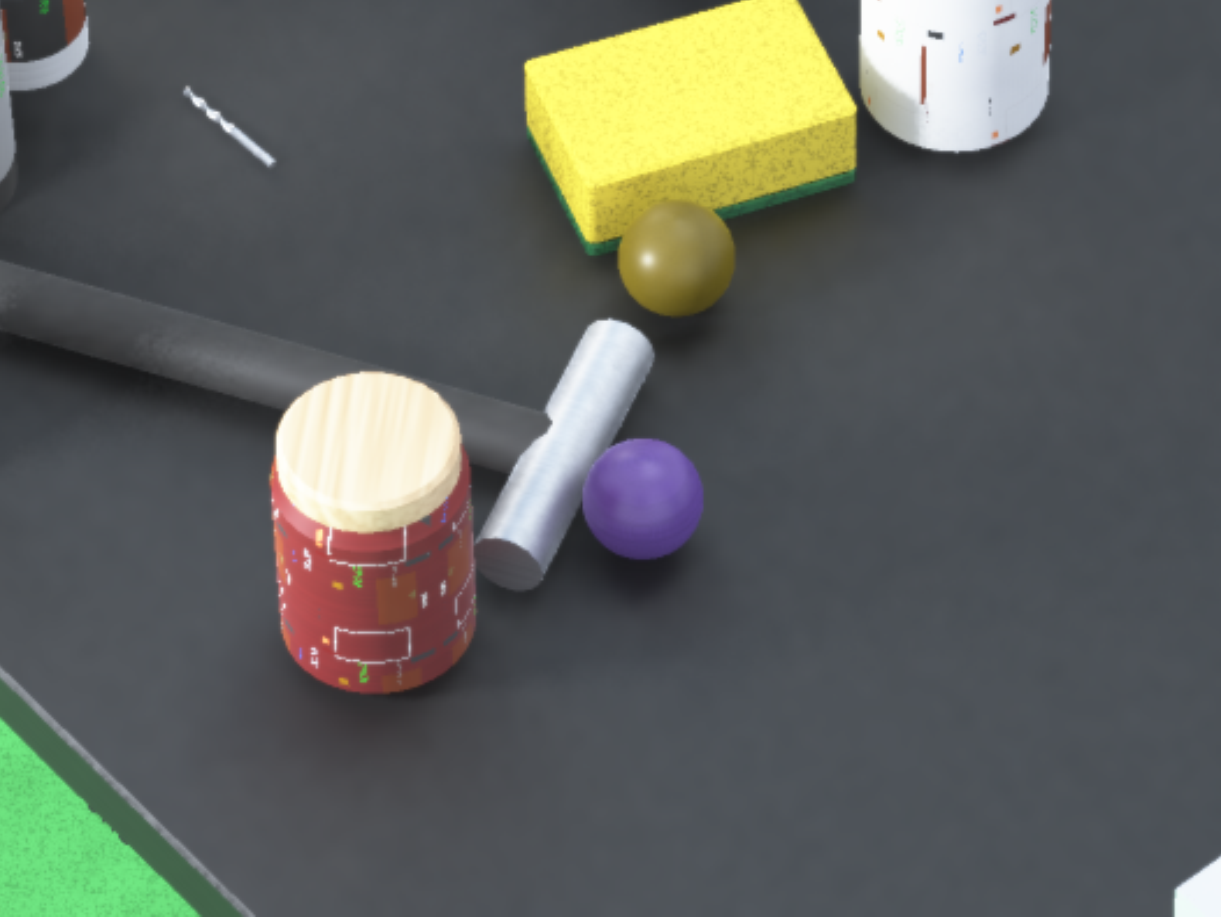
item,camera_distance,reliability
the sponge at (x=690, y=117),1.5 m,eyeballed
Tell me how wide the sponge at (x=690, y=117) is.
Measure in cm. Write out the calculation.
Distance from the camera: about 273.3 cm
Edges: (663, 24), (718, 214)
Size in pixels = sqrt((718 - 663)^2 + (214 - 24)^2) = 198 px
Focal length: about 7380 px
True size = distance from the camera * size in pixels / focal length = 273.3 * 198 / 7380 = 7.3 cm
